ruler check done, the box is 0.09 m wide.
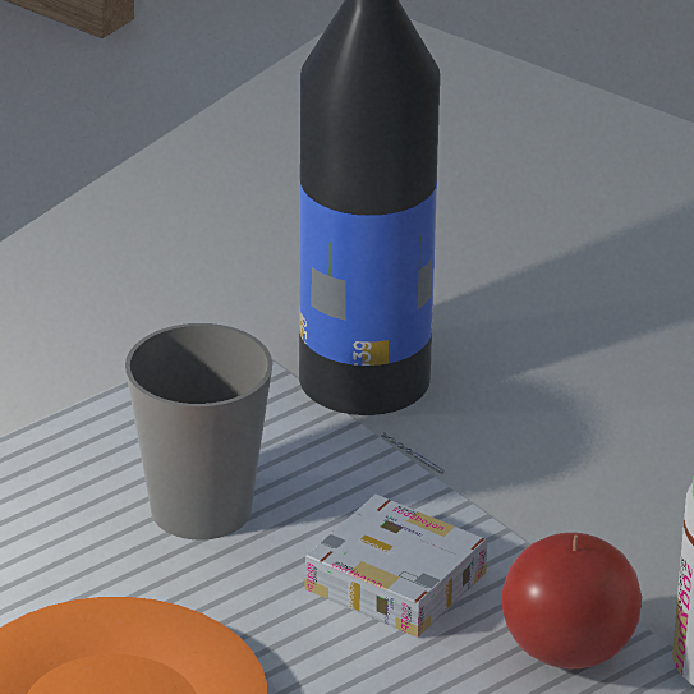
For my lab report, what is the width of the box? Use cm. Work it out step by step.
Actual size = 9.0 cm (from the question)
No estimate is needed, so the answer is 9.0 cm.
